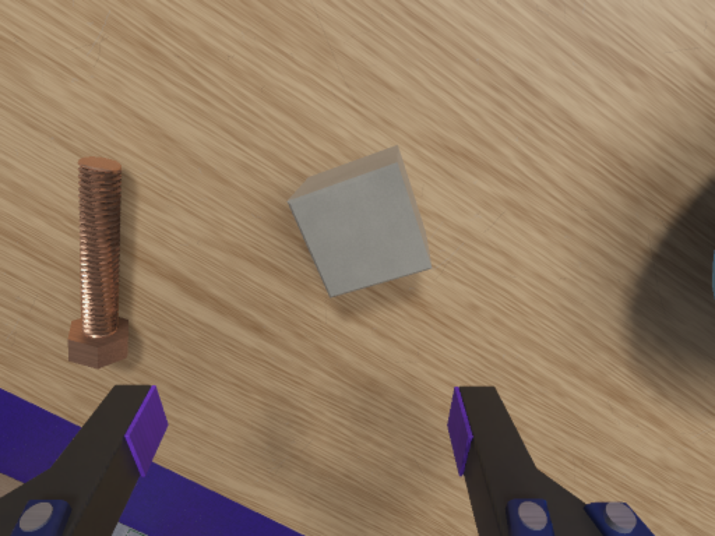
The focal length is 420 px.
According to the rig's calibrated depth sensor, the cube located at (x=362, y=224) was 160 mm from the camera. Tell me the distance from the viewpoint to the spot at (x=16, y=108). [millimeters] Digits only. 199
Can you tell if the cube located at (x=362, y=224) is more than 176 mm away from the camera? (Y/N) N
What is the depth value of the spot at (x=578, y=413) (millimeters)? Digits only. 244
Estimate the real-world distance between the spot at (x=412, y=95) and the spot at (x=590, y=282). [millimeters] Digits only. 127
